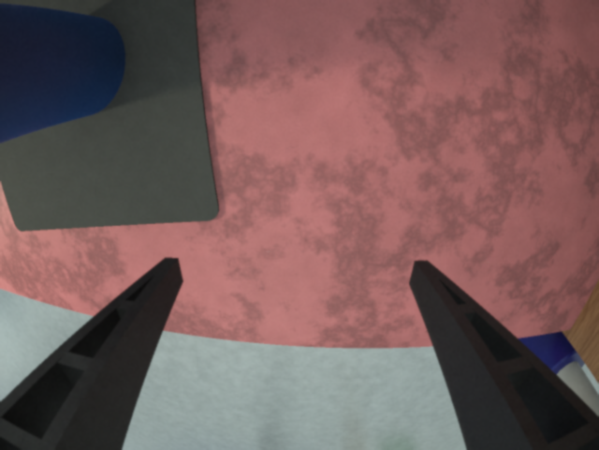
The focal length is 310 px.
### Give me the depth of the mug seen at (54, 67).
The depth is 9.8cm.

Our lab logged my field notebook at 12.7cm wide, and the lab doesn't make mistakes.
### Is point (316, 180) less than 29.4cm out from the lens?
yes

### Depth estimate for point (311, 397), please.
That's 146.7cm.

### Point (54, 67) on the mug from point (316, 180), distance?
Straight line: 16.4cm.

